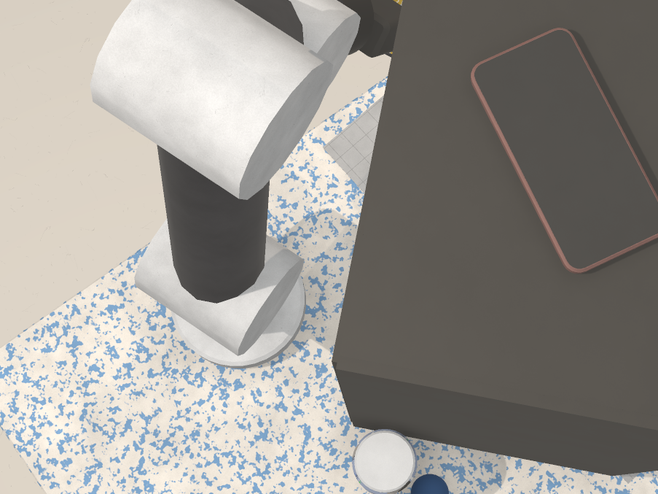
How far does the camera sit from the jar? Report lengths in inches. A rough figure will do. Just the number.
50
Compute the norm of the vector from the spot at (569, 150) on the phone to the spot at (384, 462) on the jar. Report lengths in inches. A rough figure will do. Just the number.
20
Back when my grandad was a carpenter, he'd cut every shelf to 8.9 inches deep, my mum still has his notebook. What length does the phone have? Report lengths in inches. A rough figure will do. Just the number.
6
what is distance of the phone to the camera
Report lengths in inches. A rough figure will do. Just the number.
33
